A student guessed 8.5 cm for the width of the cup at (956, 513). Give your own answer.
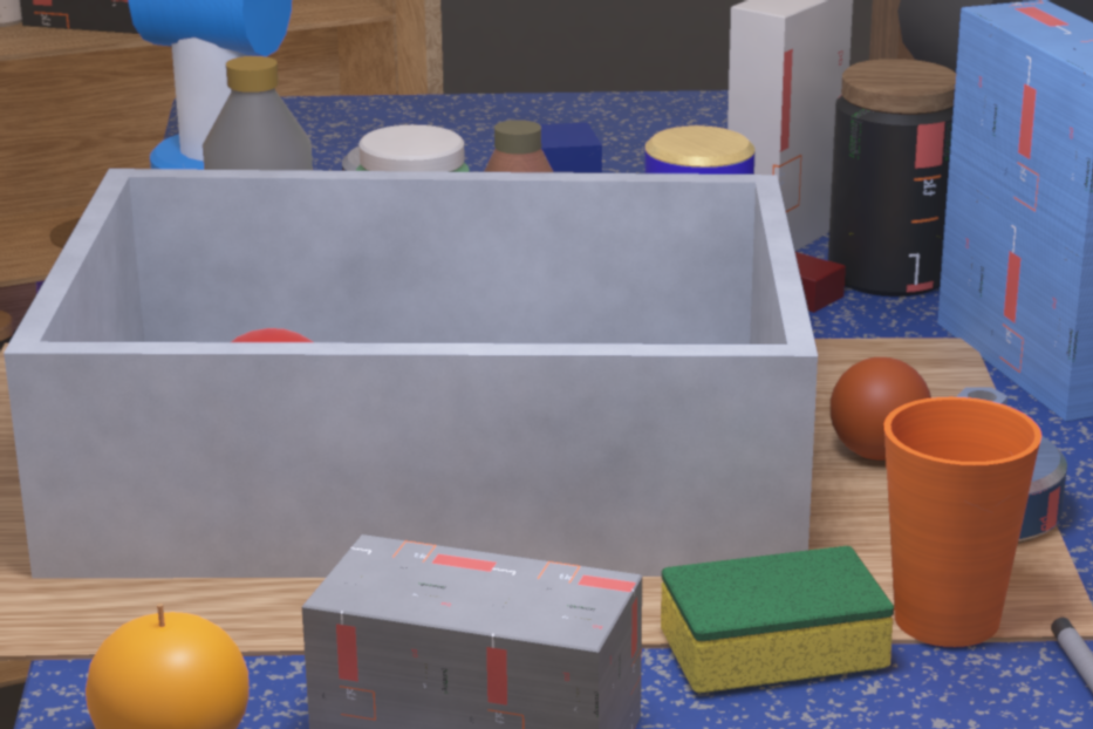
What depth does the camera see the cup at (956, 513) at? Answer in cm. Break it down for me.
Actual span ~ 6.1 cm
Opposite edges: (889, 522), (1022, 522)
Span in pixels = 1022 - 889 = 133 px
Focal length ~ 2260 px
Depth = focal length * actual span / span in pixels = 2260 * 6.1 / 133 = 103.7 cm
